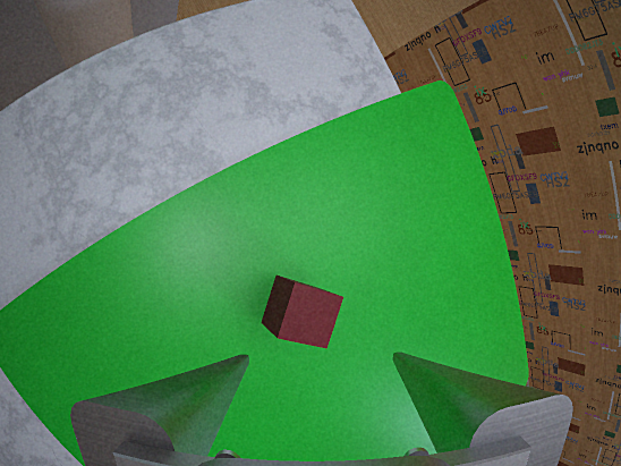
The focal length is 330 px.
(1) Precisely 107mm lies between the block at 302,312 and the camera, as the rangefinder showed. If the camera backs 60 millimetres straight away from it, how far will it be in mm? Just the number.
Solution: 167
